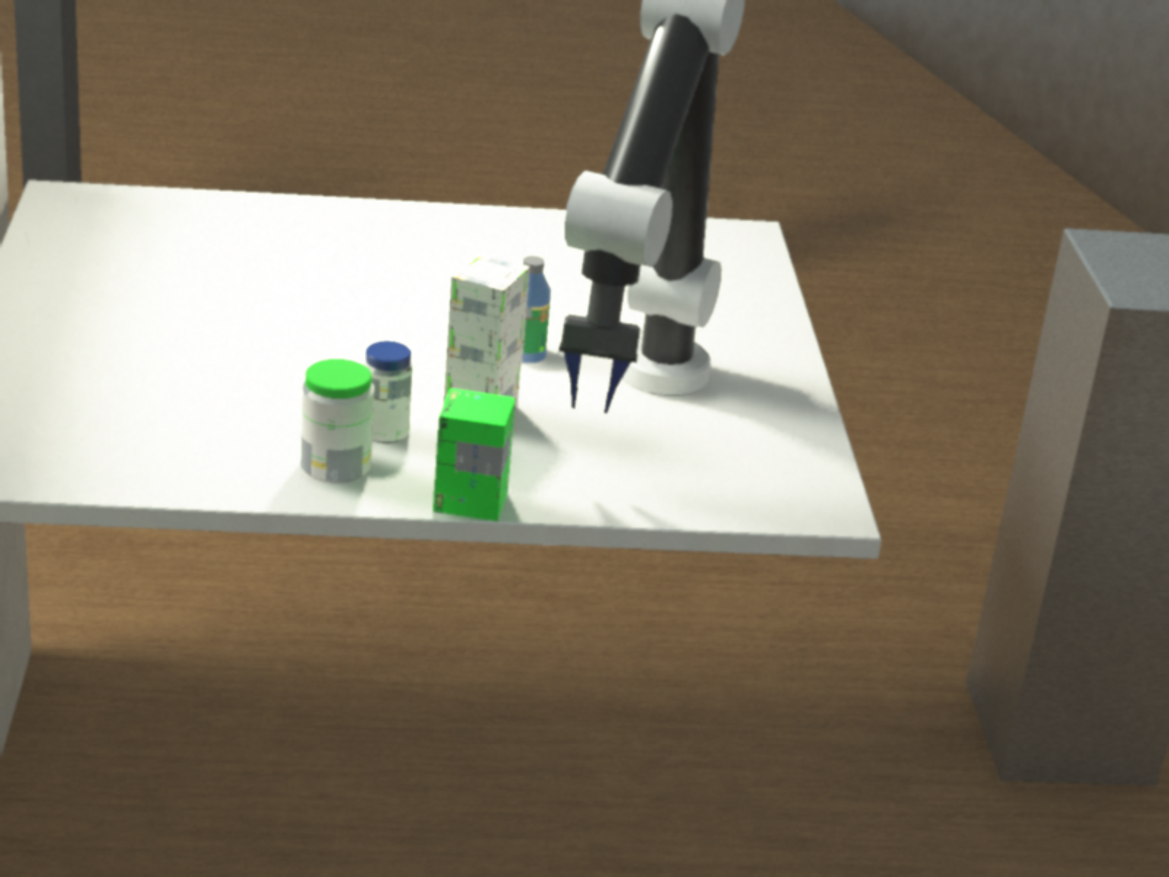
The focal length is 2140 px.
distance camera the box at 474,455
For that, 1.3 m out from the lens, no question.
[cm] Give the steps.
Depth ≈ 130.0 cm (as stated)
Answer: 130.0 cm
